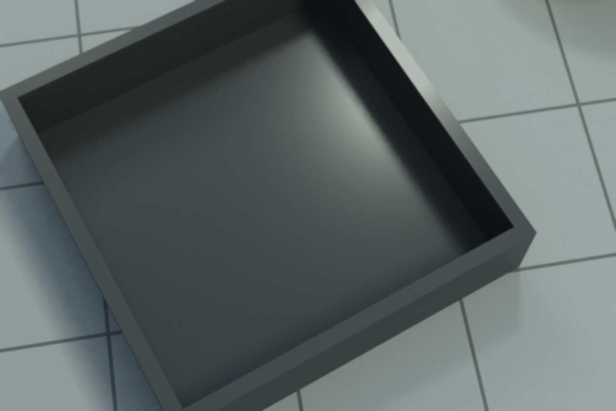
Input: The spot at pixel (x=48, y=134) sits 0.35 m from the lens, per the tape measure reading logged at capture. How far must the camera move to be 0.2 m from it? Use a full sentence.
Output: It works out to 0.15 m.
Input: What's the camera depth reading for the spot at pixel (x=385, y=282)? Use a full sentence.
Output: The distance from the camera to the spot at pixel (x=385, y=282) is 0.33 m.
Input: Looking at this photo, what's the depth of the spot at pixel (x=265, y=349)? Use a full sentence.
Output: Measured from the camera, the spot at pixel (x=265, y=349) is 0.321 m away.
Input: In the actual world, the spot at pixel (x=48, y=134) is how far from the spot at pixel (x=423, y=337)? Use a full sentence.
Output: The Euclidean distance from the spot at pixel (x=48, y=134) to the spot at pixel (x=423, y=337) measures 0.135 m.
